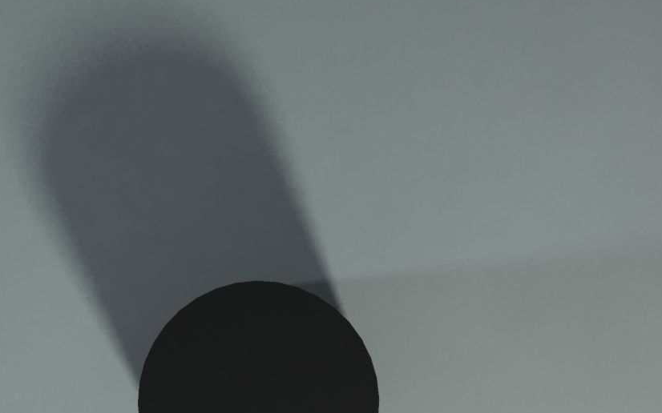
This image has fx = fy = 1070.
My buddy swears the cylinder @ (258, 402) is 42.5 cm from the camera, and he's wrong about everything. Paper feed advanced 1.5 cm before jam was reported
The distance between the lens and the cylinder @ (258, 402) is 20.4 cm.
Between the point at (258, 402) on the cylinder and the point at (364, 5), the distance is 9.5 cm.
